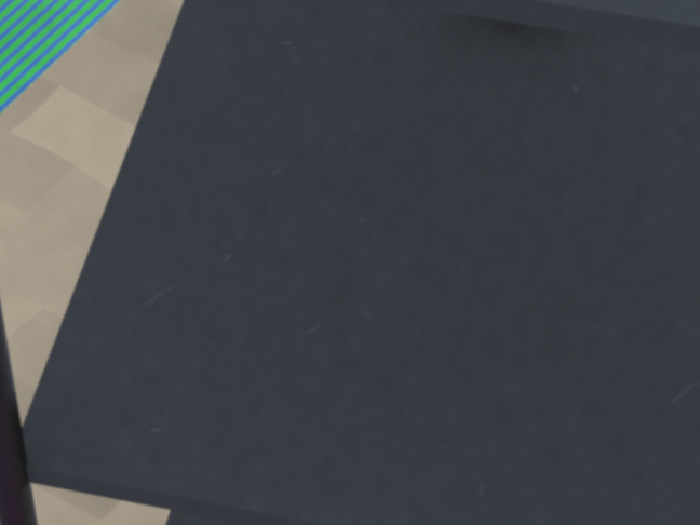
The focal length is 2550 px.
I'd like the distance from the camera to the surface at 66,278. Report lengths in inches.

Estimated at 60.8 in.

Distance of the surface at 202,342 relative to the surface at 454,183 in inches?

4.5 in

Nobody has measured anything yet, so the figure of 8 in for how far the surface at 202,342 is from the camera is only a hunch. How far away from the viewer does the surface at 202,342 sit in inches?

The surface at 202,342 sits about 34.4 in away.

